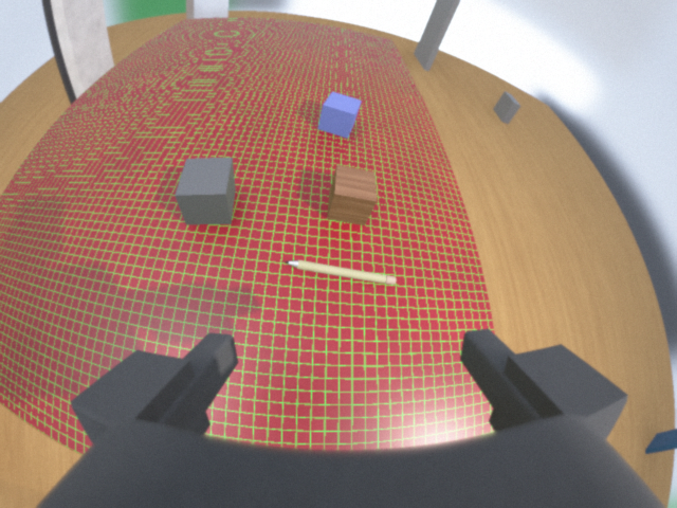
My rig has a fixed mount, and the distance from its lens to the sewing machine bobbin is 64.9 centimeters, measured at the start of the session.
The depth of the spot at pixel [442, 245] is 26.8 centimeters.
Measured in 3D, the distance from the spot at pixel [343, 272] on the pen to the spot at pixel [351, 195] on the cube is 6.4 centimeters.
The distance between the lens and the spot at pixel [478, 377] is 7.9 centimeters.
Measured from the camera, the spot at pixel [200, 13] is 145.4 centimeters away.
